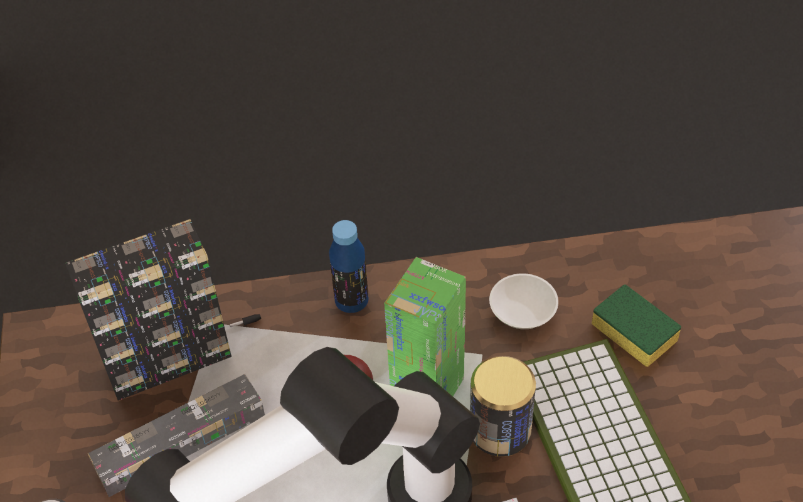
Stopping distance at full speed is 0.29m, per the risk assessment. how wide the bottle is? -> Roughly 0.04m.
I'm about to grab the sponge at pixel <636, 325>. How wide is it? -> Roughly 0.07m.
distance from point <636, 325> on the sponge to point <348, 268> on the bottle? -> Roughly 0.37m.
